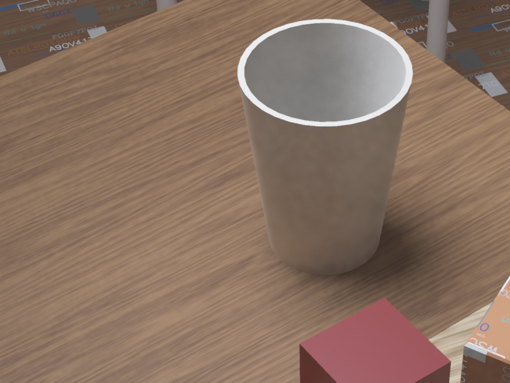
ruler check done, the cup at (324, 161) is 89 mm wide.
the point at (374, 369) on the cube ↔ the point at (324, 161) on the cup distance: 127 mm.
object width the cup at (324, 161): 89 mm.
